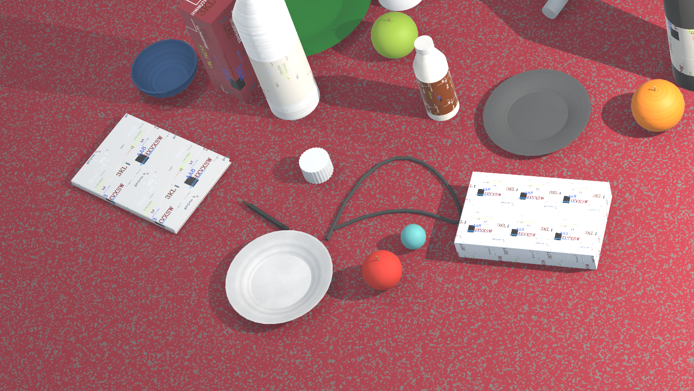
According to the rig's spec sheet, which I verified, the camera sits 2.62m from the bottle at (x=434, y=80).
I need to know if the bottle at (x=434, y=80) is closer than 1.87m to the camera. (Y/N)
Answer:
N
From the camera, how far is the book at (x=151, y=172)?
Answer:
~2.75m
